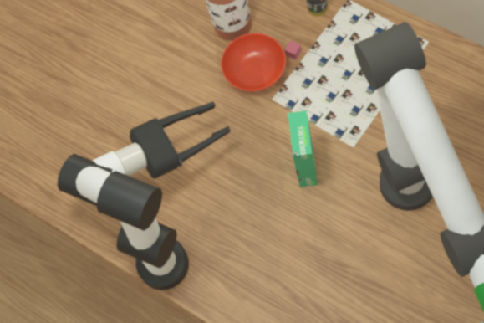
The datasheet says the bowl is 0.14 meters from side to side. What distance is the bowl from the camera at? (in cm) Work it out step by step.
Actual size: about 14.0 cm (given)
Edges: (221, 62), (285, 62)
Apparent size = 285 - 221 = 64 px
Focal length: about 1030 px
Distance = focal length * actual size / apparent size = 1030 * 14.0 / 64 = 225.3 cm
